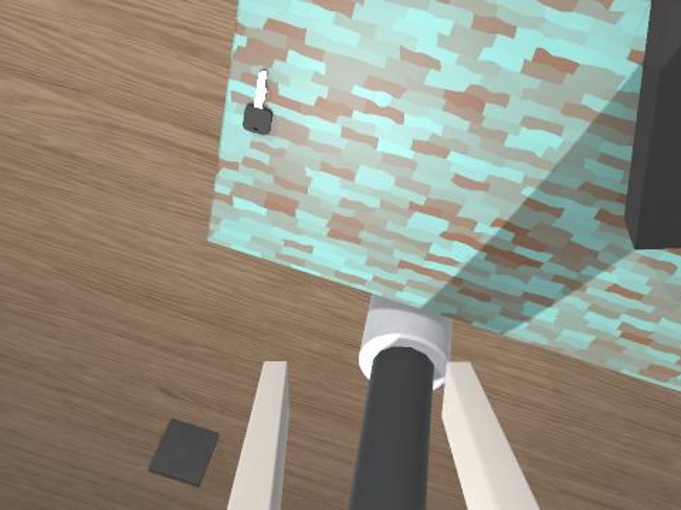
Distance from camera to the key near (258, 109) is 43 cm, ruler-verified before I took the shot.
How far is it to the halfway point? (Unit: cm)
21.5
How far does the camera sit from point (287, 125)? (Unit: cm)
43.8
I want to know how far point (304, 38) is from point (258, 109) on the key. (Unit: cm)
6.4
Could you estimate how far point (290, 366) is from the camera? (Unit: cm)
180.4
